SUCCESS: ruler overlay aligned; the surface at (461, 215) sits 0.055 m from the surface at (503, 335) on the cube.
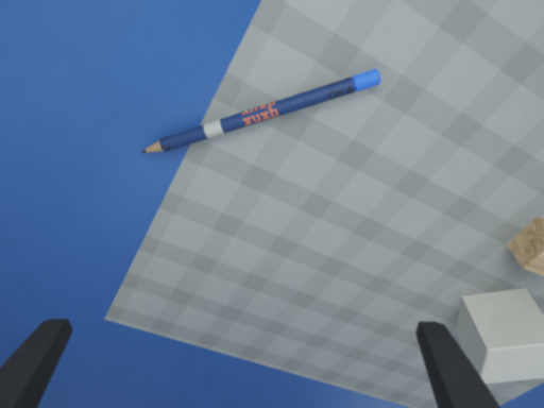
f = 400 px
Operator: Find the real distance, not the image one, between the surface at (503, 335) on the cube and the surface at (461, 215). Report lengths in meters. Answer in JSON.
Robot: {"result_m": 0.055}
